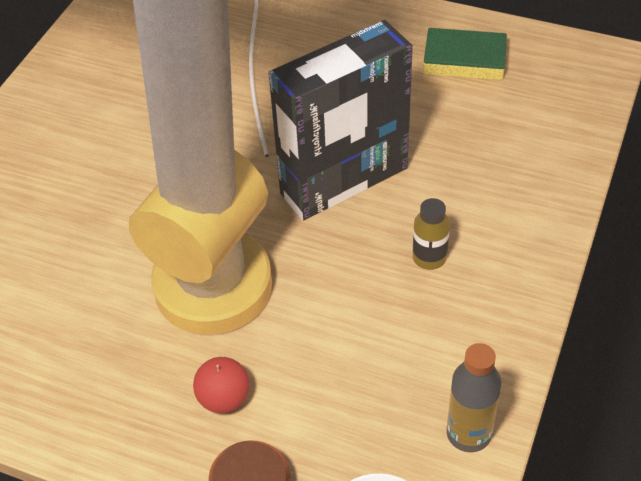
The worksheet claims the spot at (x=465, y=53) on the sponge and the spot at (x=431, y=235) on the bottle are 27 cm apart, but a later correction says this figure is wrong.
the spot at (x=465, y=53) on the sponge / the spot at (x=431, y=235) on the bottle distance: 37.6 cm.
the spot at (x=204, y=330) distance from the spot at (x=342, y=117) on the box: 30.1 cm.
